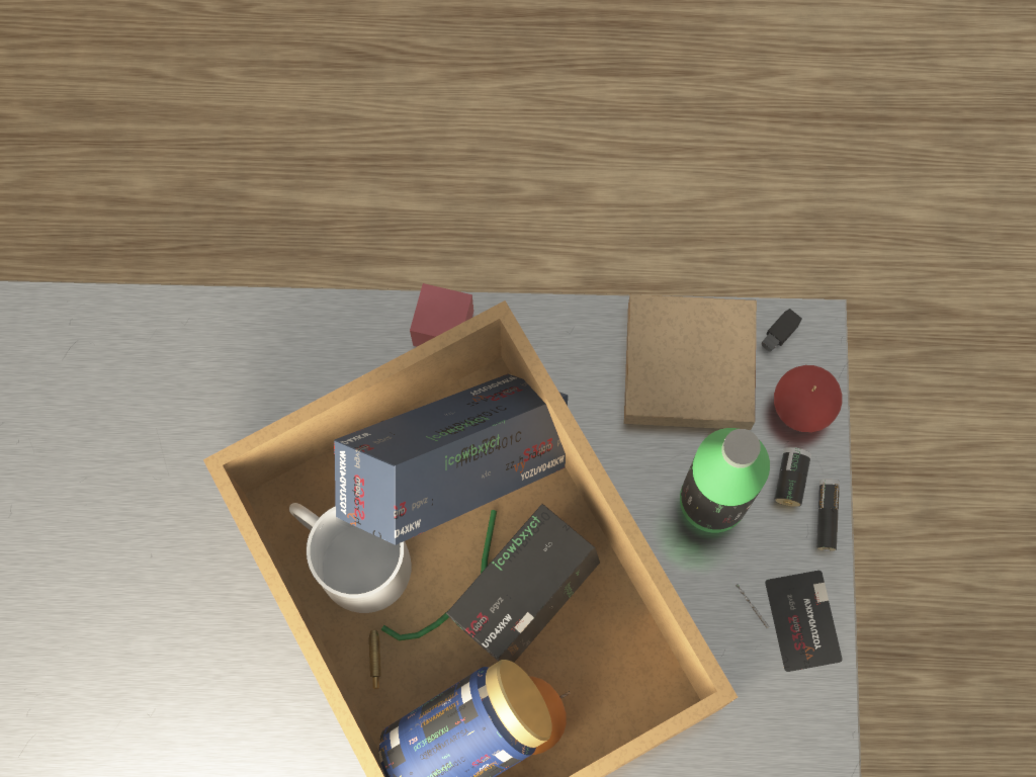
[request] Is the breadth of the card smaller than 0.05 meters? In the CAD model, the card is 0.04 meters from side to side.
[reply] yep
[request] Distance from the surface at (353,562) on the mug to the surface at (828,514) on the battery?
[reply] about 0.34 meters
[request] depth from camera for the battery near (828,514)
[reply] about 1.13 meters
